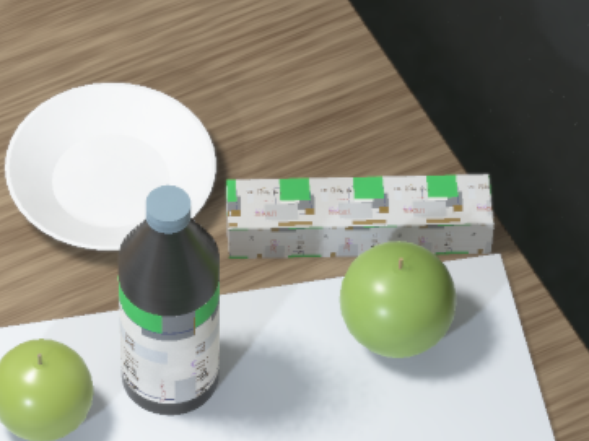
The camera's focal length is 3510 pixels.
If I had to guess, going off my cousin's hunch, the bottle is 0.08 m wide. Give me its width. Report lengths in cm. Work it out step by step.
Depth ≈ 235.0 cm
Opposite edges: (119, 300), (218, 300)
Size in the image = 218 - 119 = 99 px
Real size = depth × size in the image / focal length = 235.0 × 99 / 3510 = 6.6 cm
